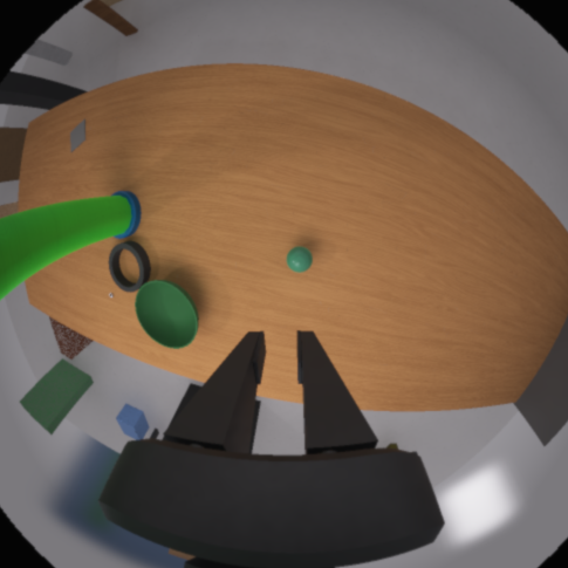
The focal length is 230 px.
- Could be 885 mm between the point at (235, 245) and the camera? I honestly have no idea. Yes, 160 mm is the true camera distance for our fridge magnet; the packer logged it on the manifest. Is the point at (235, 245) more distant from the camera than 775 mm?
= No.
